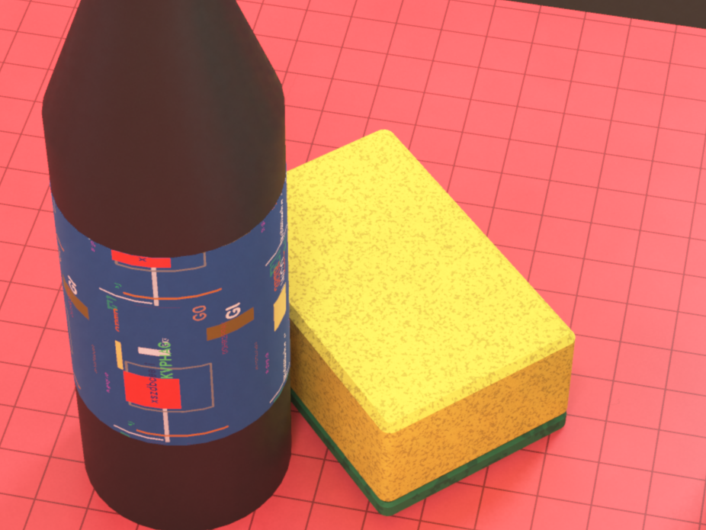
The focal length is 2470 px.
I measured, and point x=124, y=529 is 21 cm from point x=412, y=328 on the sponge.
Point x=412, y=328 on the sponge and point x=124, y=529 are 21 cm apart.
